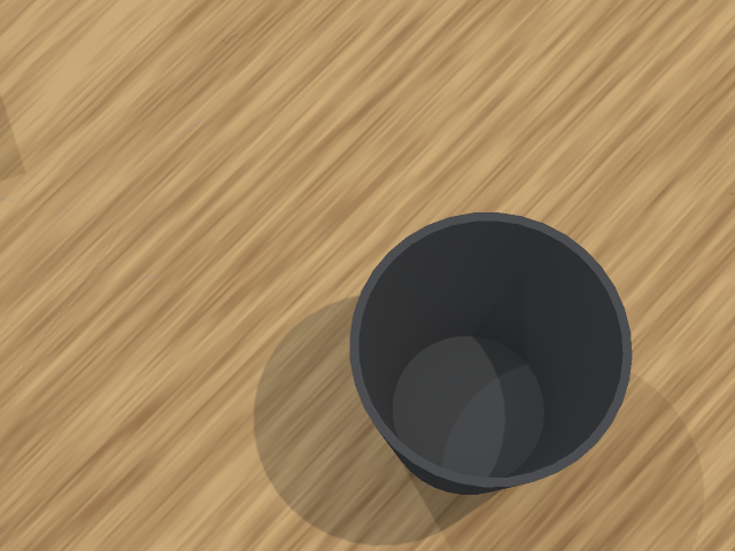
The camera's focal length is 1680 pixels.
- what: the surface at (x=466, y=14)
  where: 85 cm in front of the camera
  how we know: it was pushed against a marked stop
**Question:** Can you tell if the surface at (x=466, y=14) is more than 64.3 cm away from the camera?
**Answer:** yes

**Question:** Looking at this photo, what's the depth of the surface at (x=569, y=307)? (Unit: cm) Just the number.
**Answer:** 71.7

